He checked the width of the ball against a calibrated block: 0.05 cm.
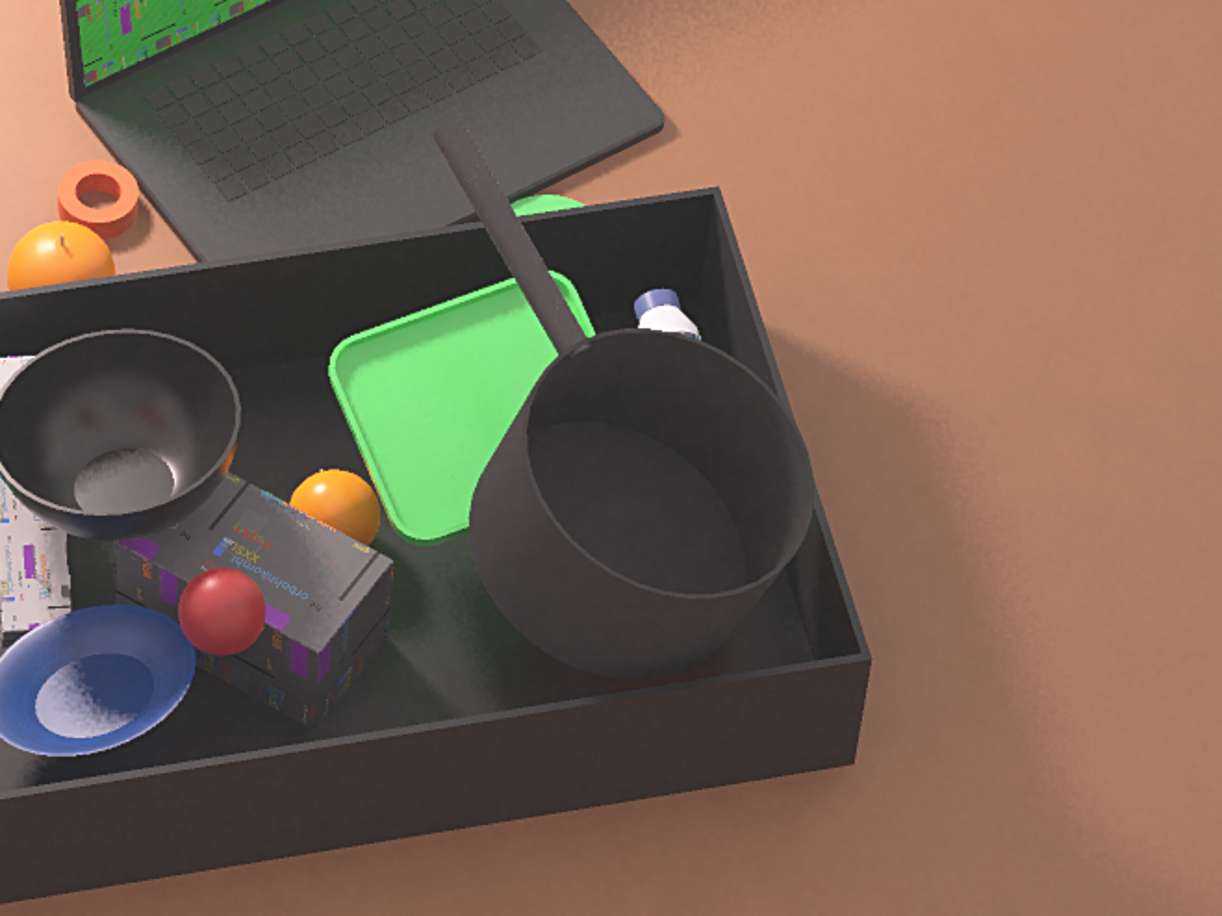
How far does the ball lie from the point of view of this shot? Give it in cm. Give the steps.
0.05 cm can't be right, so I'll go by the picture.
Physical size: about 5.5 cm
Edge pixels: (178, 611), (264, 611)
Apparent size = 264 - 178 = 86 px
Focal length: about 7560 px
Depth = focal length * physical size / apparent size = 7560 * 5.5 / 86 = 483.5 cm
